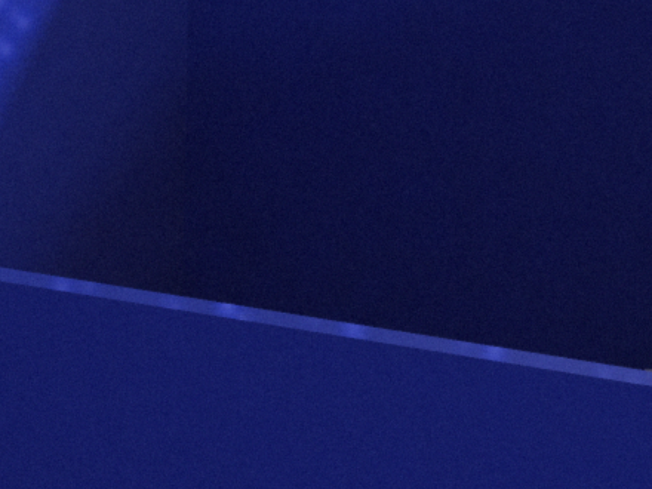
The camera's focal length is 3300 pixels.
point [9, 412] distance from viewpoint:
28.1 inches
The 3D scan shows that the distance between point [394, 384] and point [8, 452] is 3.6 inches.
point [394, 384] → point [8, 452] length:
3.6 inches
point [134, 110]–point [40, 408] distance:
13.3 inches
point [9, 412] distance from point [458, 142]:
15.2 inches
